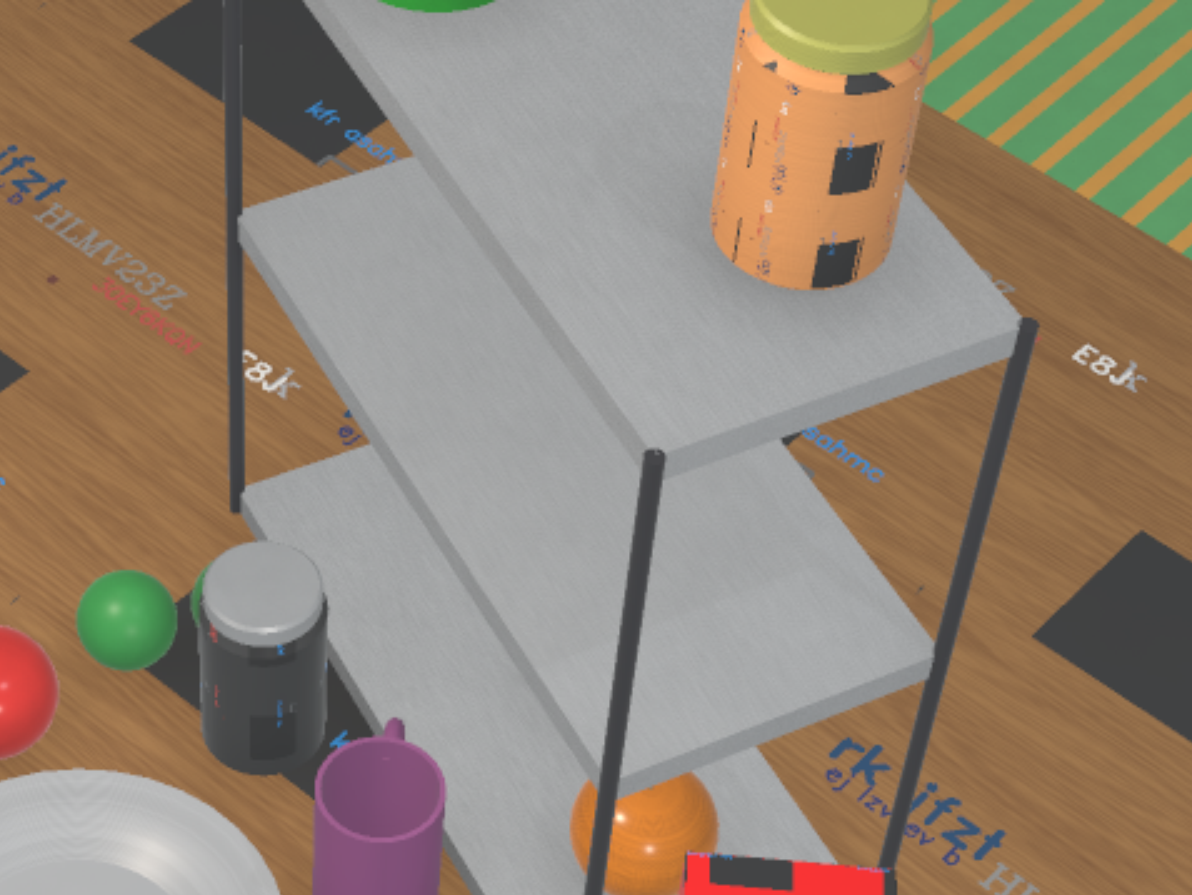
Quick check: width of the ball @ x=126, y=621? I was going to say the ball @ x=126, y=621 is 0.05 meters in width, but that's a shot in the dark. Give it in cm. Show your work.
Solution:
Depth ≈ 175.3 cm
Endpoints: (76, 620), (176, 620)
Size in the image = 176 - 76 = 100 px
Focal length ≈ 3160 px
True size = depth * size in the image / focal length = 175.3 * 100 / 3160 = 5.5 cm
